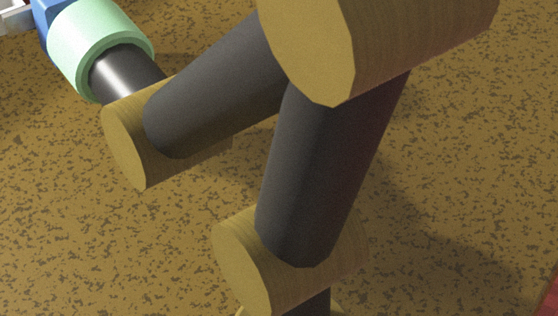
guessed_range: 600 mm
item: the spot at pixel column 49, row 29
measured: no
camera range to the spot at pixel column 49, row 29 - 668 mm
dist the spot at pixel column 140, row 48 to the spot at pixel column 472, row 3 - 365 mm
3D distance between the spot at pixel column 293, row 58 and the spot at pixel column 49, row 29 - 372 mm
